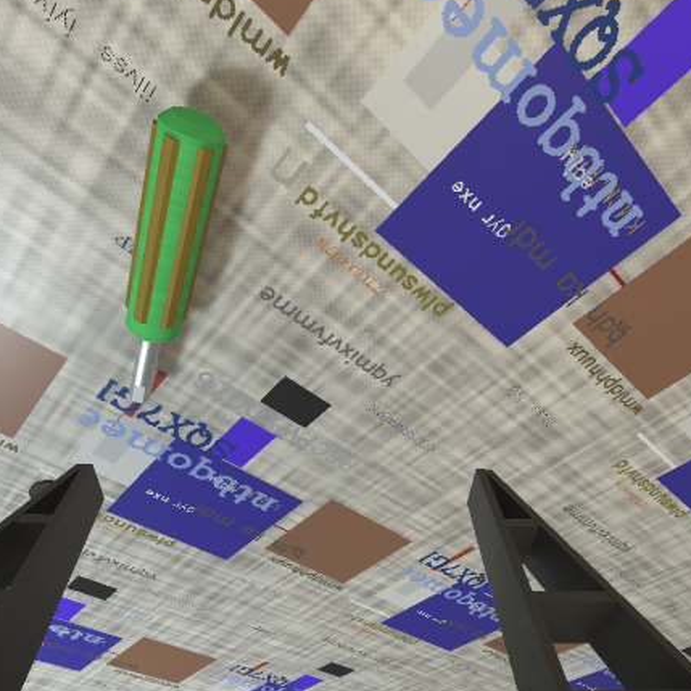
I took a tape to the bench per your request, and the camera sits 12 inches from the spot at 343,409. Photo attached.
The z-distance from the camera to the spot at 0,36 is 7.5 inches.
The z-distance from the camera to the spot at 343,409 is 12 inches.
